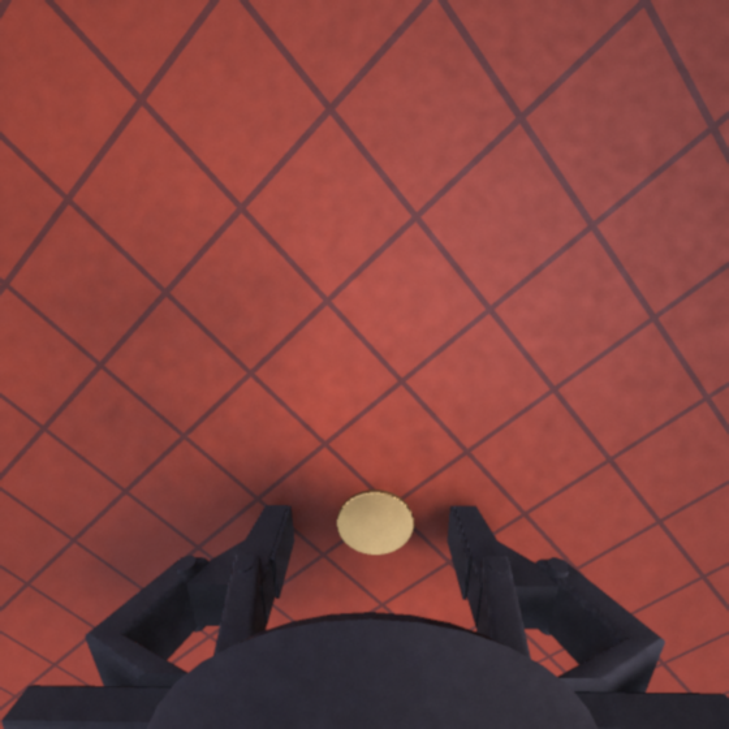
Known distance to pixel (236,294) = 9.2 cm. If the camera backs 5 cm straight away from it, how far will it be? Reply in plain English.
Going by the figure you gave, it's 14.2 cm.
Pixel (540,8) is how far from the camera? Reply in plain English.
Pixel (540,8) is at a depth of 7.2 cm.
